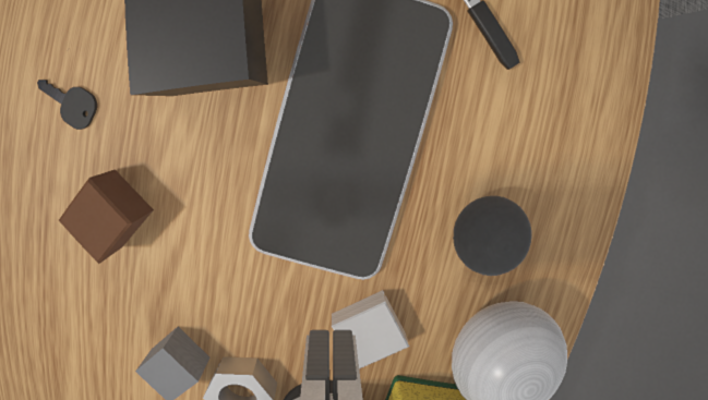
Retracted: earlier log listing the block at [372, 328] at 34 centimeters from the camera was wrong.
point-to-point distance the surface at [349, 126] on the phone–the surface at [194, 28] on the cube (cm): 9.4
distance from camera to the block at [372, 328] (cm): 24.9
